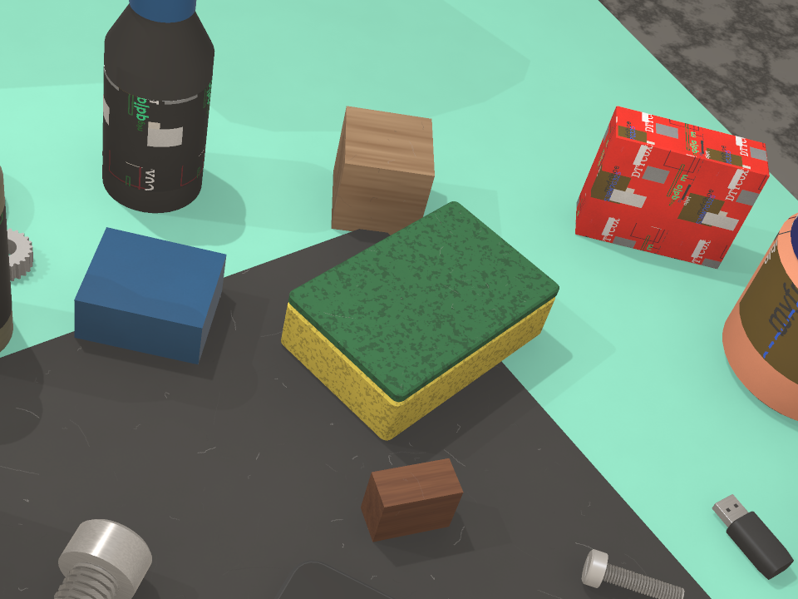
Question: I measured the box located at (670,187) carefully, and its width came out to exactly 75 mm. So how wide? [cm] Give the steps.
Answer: Real size = 7.5 cm (your figure)
Answer: 7.5 cm
